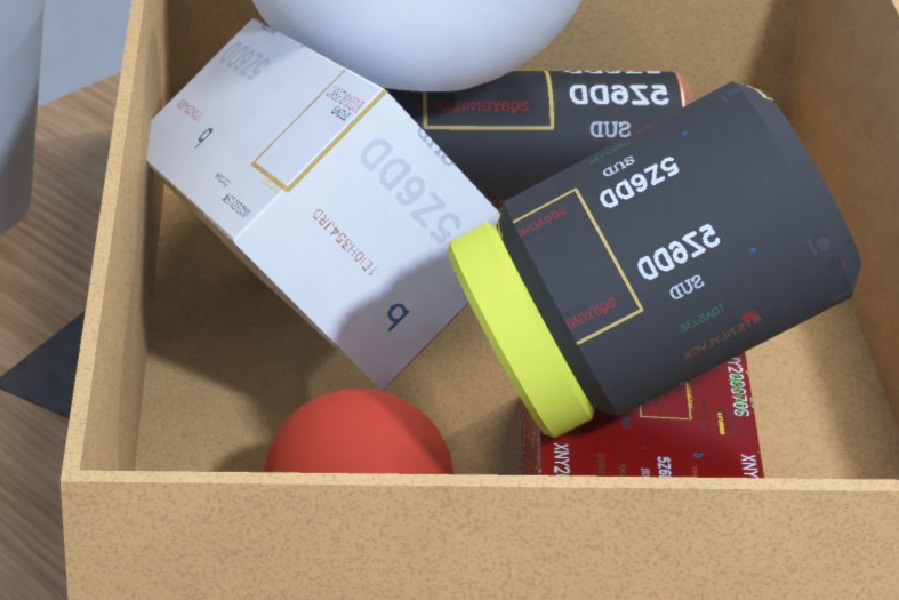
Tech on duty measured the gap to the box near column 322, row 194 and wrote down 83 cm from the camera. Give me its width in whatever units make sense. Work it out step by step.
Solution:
Depth = 83.0 cm (from the question)
Edge pixels: (252, 270), (408, 114)
Size in pixels = sqrt((408 - 252)**2 + (270 - 114)**2) = 221 px
Focal length ~ 2210 px
Physical size = depth * size in pixels / focal length = 83.0 * 221 / 2210 = 8.3 cm
